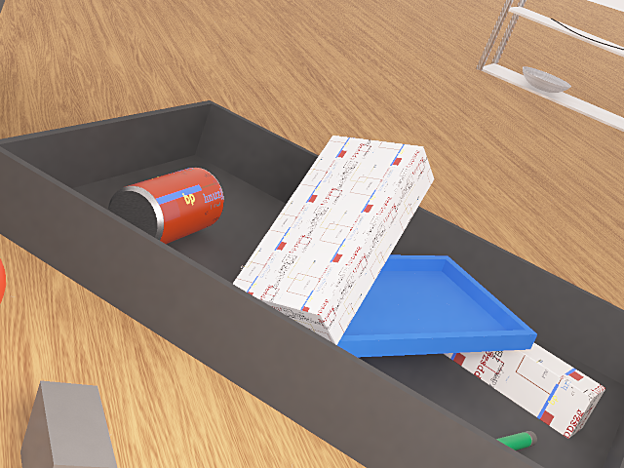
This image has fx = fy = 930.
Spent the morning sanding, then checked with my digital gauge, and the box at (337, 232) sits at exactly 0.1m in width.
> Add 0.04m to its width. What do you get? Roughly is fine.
0.14m.
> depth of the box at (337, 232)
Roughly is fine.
0.77m.
